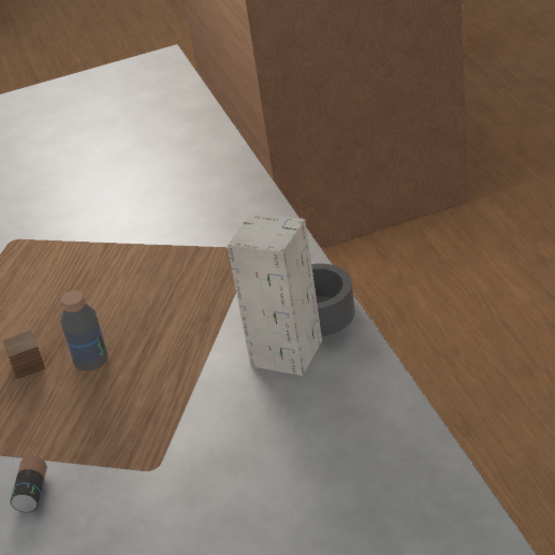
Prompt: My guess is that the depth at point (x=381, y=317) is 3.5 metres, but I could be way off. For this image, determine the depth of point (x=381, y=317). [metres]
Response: 2.6 metres.

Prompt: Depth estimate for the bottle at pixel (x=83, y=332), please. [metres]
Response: Its depth is about 1.49 metres.

